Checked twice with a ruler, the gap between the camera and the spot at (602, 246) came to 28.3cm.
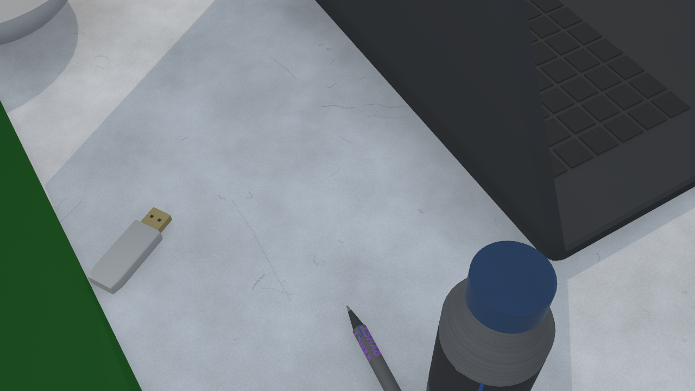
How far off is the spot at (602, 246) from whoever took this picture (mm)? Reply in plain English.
It's 283 mm.
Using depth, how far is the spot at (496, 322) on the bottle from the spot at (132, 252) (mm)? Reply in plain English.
157 mm
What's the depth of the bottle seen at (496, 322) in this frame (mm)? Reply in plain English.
The camera is 180 mm from the bottle seen at (496, 322).
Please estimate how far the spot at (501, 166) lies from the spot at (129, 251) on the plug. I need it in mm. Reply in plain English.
I get 148 mm.
